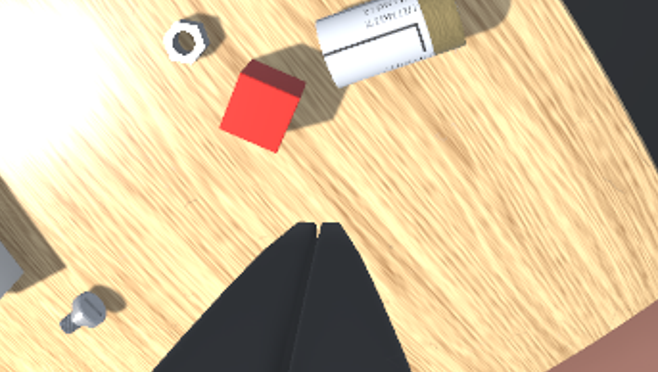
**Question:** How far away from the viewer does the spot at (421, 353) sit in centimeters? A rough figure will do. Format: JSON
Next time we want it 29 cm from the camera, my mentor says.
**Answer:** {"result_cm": 34}

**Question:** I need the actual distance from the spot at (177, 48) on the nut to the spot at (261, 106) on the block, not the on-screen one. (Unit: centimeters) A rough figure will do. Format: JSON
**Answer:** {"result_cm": 6}

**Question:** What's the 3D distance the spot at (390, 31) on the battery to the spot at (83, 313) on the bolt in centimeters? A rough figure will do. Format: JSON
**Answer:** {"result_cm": 25}

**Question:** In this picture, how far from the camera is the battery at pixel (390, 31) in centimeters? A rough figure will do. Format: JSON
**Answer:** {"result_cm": 22}

